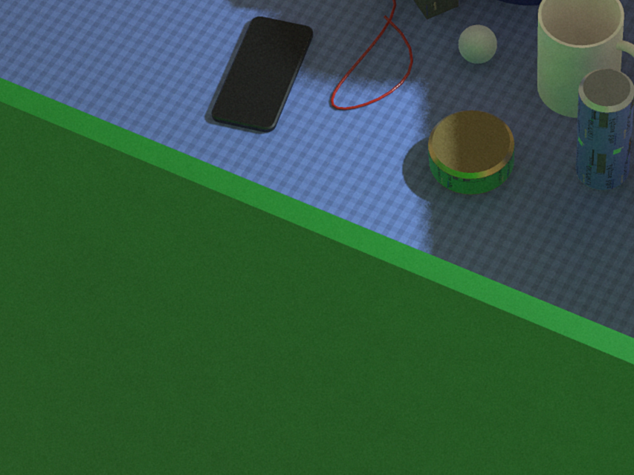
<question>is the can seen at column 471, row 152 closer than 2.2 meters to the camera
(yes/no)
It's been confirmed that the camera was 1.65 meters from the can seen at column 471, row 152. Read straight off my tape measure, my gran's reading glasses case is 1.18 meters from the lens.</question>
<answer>yes</answer>
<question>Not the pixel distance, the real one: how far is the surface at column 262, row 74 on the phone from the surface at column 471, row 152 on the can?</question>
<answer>Measured in 3D, the distance from the surface at column 262, row 74 on the phone to the surface at column 471, row 152 on the can is 0.18 meters.</answer>
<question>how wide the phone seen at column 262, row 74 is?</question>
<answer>The phone seen at column 262, row 74 has a width of 0.05 meters.</answer>
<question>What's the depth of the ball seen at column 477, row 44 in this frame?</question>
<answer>Relative to the camera, the ball seen at column 477, row 44 sits at a depth of 1.71 meters.</answer>
